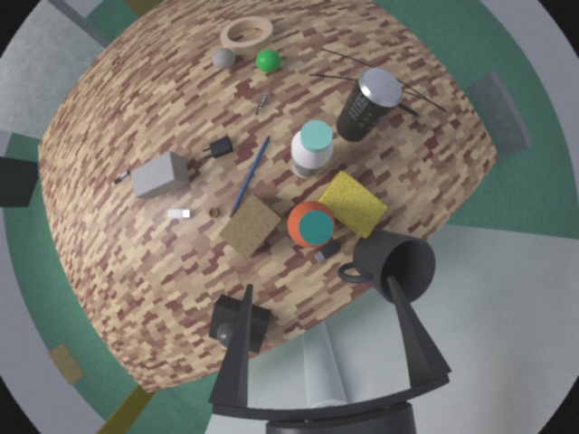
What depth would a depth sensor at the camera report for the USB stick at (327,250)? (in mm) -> 303 mm.
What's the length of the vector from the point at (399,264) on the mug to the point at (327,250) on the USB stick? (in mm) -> 123 mm.
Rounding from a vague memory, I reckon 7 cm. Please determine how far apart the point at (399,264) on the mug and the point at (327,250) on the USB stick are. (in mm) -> 123 mm.
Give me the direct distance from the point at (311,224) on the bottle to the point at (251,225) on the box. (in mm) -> 112 mm.
